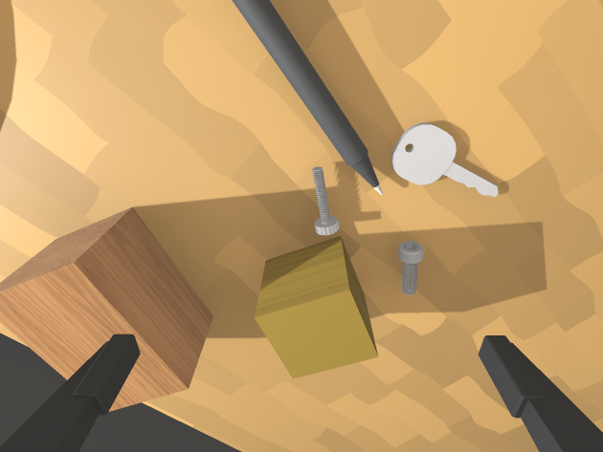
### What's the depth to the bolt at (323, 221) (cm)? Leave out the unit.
16

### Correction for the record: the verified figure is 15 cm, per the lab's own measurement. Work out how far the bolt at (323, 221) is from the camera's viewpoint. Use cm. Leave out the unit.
15

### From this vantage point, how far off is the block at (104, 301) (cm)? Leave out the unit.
13

